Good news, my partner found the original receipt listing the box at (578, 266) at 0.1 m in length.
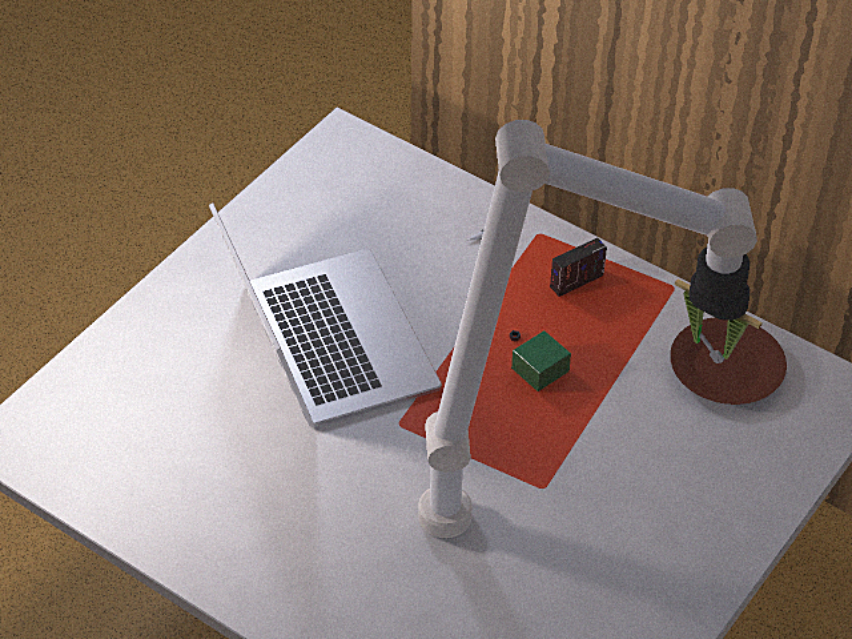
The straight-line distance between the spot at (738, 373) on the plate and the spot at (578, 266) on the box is 0.32 m.
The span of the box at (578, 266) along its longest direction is 0.1 m.
